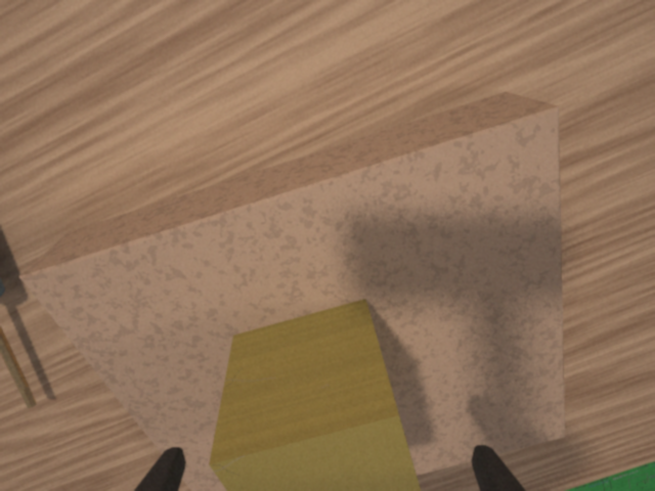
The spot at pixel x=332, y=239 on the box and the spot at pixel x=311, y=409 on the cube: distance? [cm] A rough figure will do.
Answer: 4 cm
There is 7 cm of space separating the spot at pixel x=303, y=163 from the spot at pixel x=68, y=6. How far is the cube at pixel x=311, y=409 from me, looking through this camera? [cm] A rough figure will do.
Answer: 9 cm
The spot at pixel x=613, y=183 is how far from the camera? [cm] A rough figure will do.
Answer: 14 cm
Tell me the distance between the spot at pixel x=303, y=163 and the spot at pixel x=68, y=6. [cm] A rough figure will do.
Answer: 7 cm
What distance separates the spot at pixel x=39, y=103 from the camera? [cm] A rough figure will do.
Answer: 11 cm
